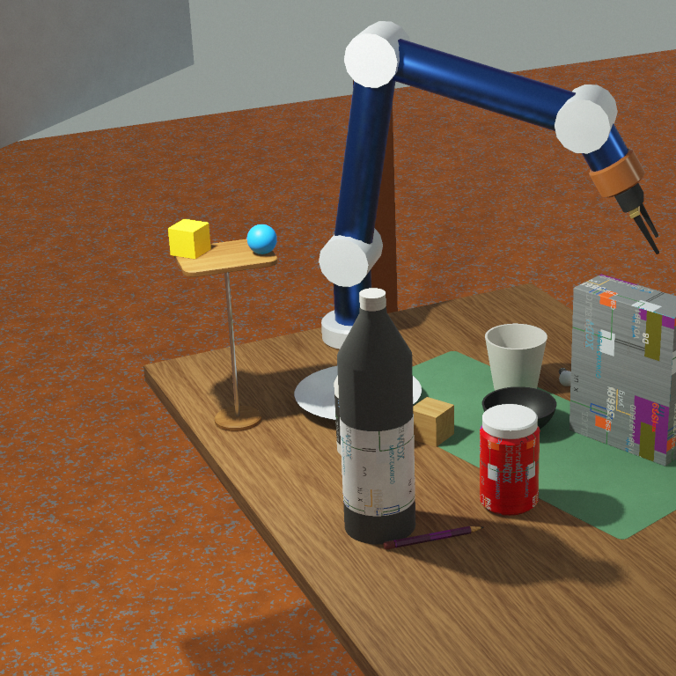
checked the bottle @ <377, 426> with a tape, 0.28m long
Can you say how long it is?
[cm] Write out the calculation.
Actual size ≈ 28.0 cm (your figure)
So the length is 28.0 cm.
